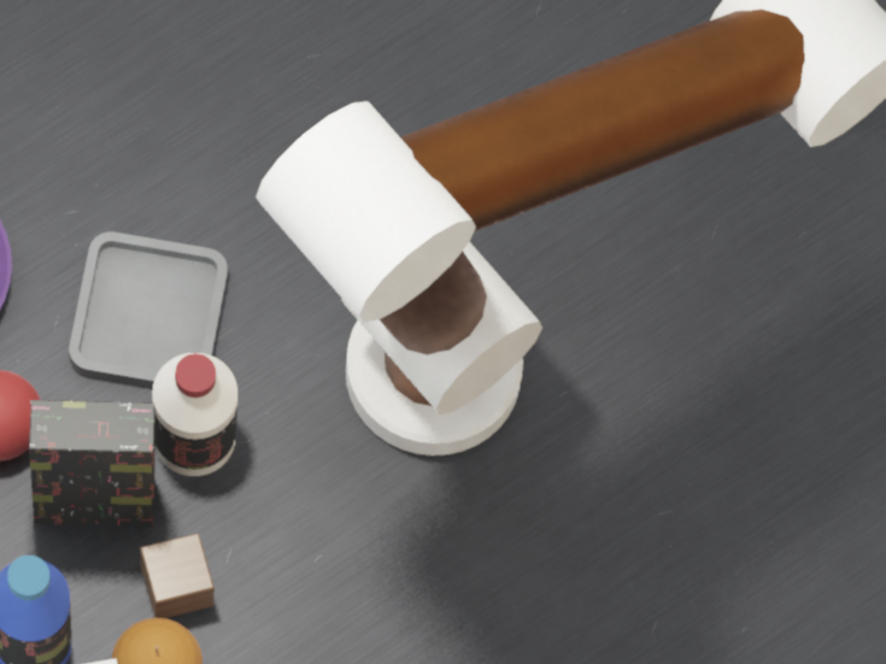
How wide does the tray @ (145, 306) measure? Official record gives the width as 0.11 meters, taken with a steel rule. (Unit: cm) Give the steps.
True size = 11.0 cm, as given
So the width is 11.0 cm.
